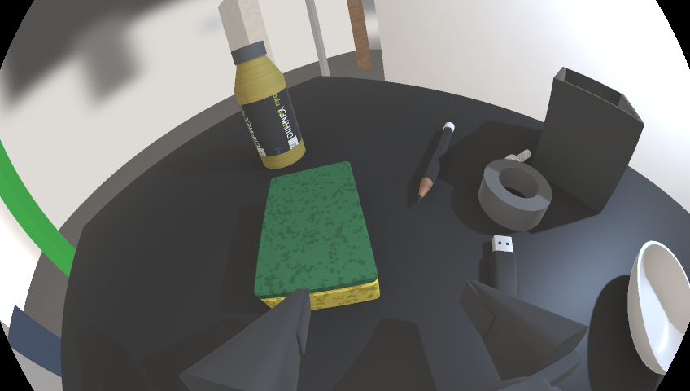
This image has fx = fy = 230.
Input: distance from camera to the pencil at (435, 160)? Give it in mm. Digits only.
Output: 168
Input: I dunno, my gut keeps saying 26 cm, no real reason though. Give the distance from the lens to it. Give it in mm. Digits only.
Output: 168
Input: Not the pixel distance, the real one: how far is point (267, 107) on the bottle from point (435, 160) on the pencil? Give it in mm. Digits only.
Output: 145
